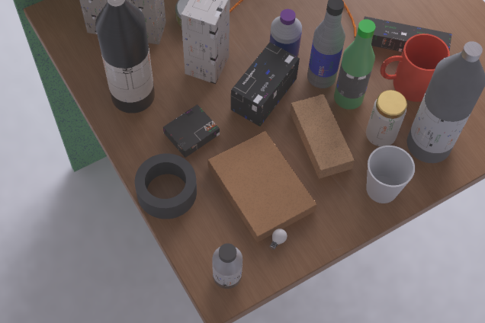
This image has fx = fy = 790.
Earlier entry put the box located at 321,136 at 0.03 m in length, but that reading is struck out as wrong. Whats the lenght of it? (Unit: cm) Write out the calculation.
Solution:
Distance ≈ 152.9 cm
Opposite edges: (306, 99), (338, 172)
Size in pixels = √((338 - 306)² + (172 - 99)²) = 80 px
True size = distance × size in pixels / focal length = 152.9 × 80 / 790 = 15.5 cm
